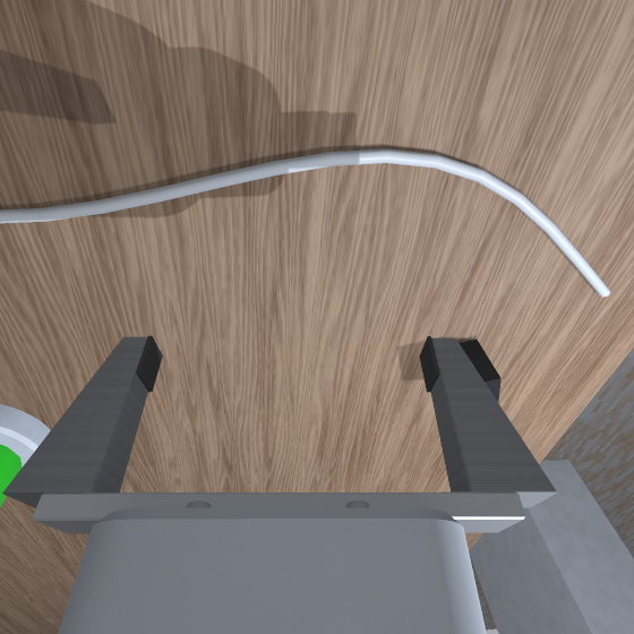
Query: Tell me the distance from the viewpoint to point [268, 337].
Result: 27.4 cm
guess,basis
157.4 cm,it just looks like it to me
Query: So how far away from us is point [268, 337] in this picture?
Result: 27.4 cm
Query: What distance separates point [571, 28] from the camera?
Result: 17.5 cm
